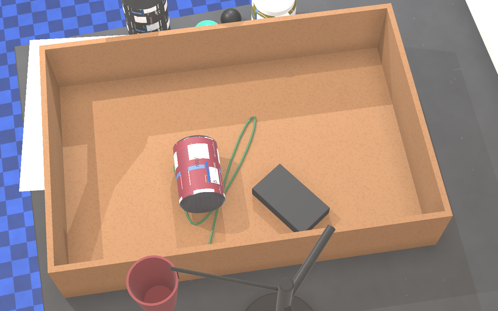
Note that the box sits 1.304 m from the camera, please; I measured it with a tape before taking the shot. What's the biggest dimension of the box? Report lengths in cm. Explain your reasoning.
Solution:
Distance from the camera = 130.4 cm (your figure)
Opposite edges: (265, 177), (316, 224)
Apparent span = √((316 - 265)² + (224 - 177)²) = 69 px
Focal length ≈ 800 px
Physical span = distance from the camera · apparent span / focal length = 130.4 · 69 / 800 = 11.2 cm
